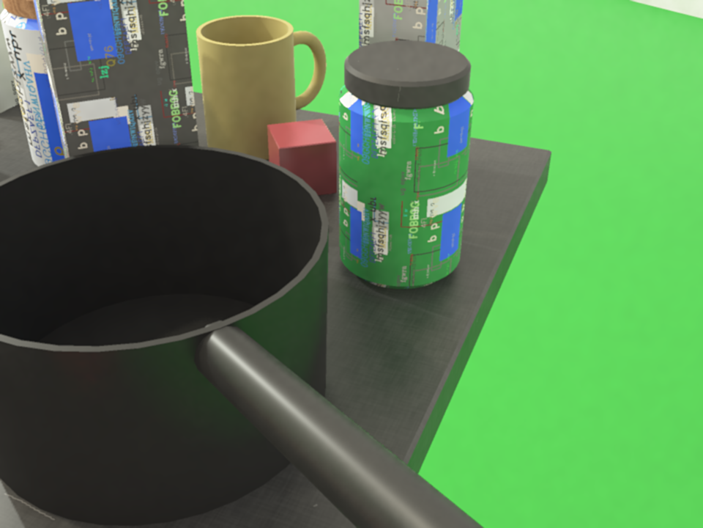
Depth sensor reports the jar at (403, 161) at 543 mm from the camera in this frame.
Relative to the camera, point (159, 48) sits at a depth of 513 mm.
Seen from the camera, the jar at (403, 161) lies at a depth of 543 mm.
